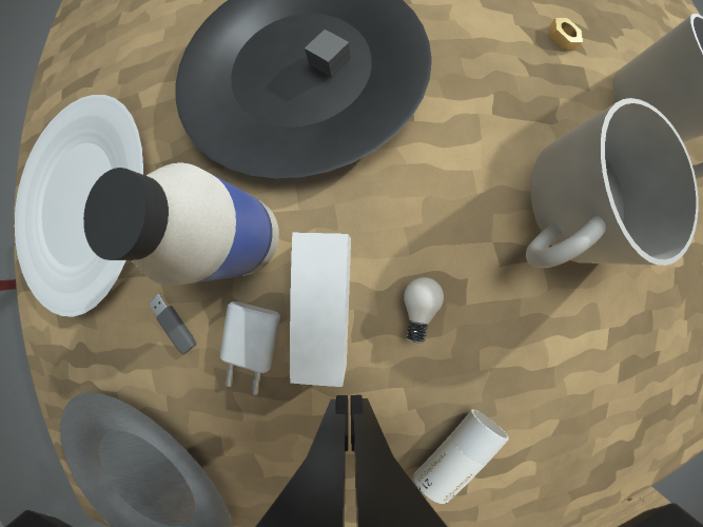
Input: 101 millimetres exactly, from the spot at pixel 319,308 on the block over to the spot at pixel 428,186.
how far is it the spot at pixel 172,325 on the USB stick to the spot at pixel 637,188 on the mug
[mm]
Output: about 343 millimetres
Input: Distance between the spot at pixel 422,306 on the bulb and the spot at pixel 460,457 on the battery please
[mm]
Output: about 100 millimetres
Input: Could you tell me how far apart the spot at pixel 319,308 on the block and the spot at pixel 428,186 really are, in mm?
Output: 101 millimetres
